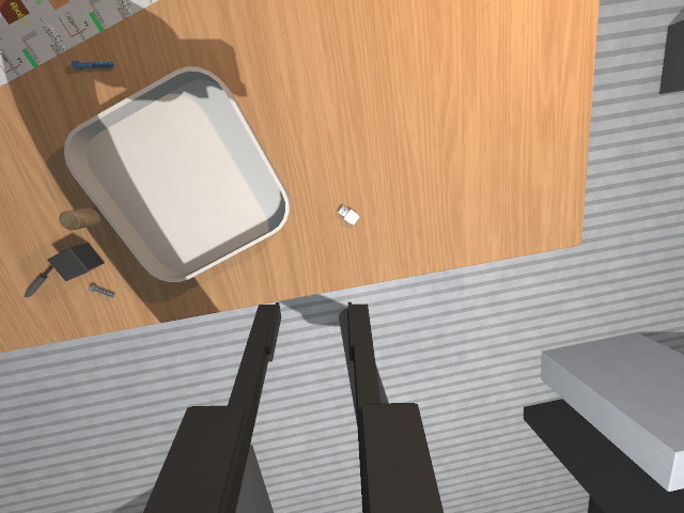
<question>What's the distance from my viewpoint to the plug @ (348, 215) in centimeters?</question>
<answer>About 41 centimetres from the camera.</answer>
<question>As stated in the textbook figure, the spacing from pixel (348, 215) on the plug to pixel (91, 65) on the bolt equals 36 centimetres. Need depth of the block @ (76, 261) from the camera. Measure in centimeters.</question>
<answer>37.1 centimetres.</answer>
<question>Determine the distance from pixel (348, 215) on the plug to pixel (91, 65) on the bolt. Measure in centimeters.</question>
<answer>36 centimetres</answer>
